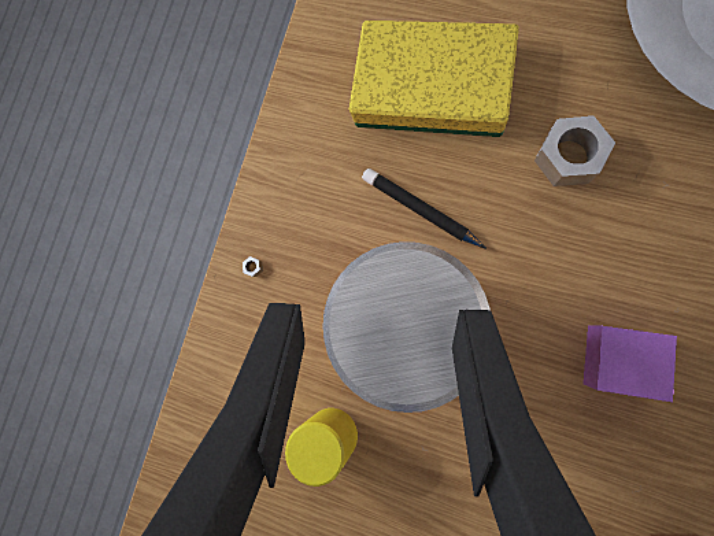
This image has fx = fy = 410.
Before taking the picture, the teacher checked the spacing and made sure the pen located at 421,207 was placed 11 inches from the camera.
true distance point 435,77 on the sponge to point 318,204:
4.7 inches
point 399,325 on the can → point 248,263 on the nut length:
6.5 inches
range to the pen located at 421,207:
11 inches
